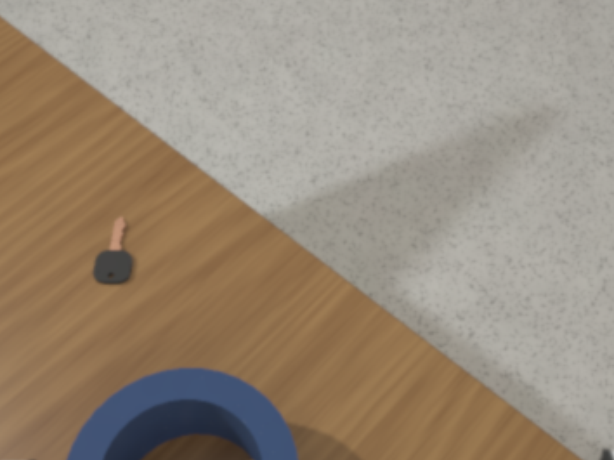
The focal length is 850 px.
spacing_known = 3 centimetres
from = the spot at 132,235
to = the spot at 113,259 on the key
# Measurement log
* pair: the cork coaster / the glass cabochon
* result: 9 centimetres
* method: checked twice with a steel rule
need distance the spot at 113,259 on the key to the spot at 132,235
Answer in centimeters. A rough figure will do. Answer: 3 centimetres
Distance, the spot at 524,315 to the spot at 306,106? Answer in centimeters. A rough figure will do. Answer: 86 centimetres
